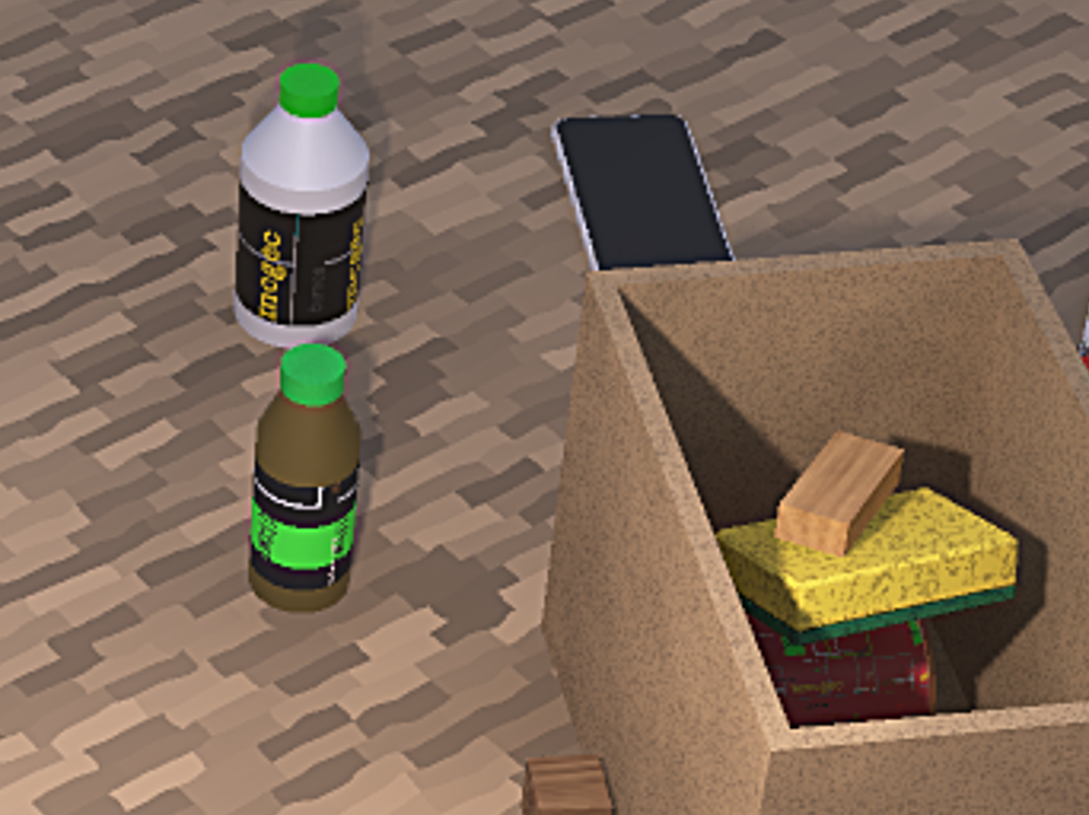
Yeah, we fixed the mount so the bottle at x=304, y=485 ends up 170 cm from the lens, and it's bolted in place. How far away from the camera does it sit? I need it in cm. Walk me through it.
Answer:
Distance from the camera = 170.0 cm (as stated)
So the depth is 170.0 cm.
